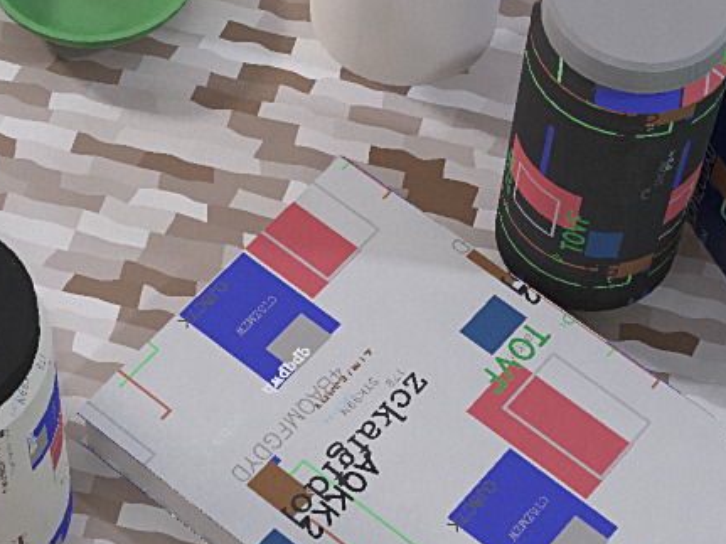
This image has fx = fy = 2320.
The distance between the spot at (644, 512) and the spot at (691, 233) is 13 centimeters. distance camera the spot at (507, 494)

76.8 centimeters.

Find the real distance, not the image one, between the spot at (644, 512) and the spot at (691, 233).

13 centimeters.

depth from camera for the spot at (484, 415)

78.3 centimeters.

